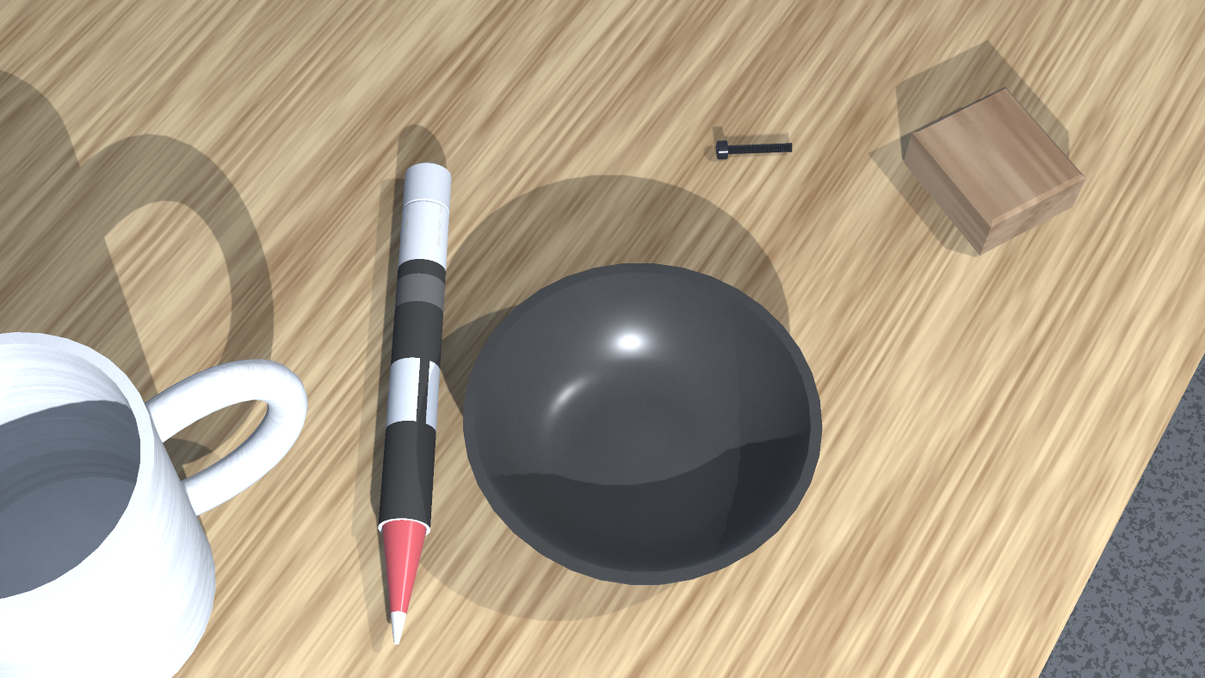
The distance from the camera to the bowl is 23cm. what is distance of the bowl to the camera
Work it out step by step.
Depth = 23.0 cm (from the question)
No estimate is needed, so the answer is 23.0 cm.
